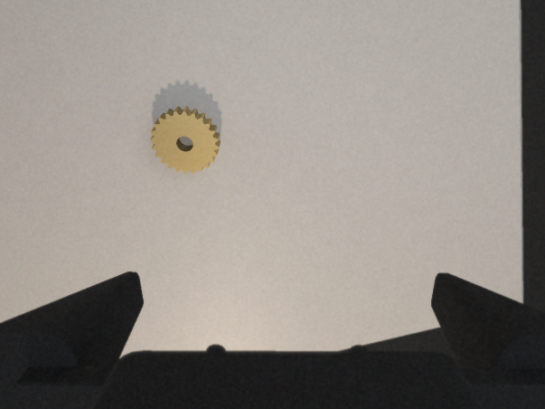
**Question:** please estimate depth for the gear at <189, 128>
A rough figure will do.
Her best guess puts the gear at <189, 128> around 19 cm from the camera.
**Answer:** Roughly 23 cm.

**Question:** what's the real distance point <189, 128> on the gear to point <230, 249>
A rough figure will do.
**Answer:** roughly 10 cm

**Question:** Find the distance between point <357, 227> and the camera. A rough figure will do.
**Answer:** Maybe 28 cm.

